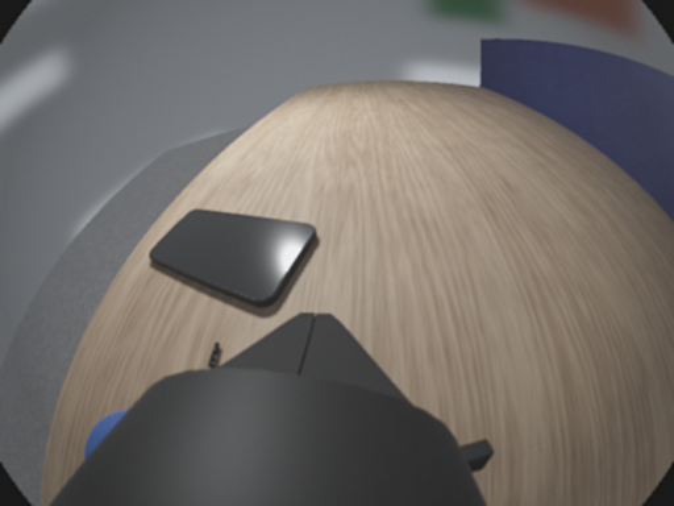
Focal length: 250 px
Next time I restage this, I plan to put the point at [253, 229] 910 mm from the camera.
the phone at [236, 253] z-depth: 172 mm
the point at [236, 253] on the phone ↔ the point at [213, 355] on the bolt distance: 78 mm
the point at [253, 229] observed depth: 190 mm
